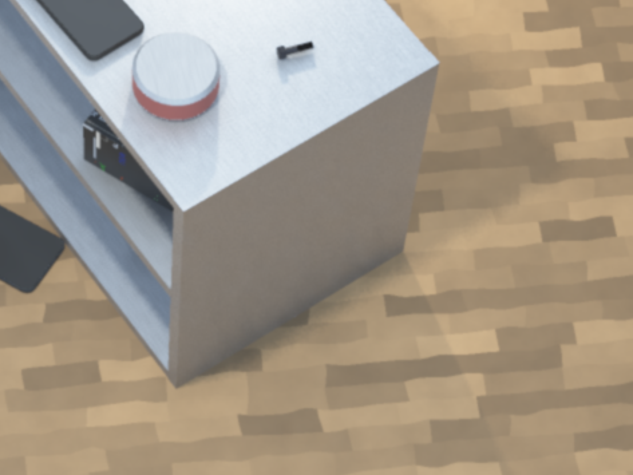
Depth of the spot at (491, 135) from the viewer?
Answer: About 2.94 m
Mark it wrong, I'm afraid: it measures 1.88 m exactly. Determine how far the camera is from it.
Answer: 1.88 m
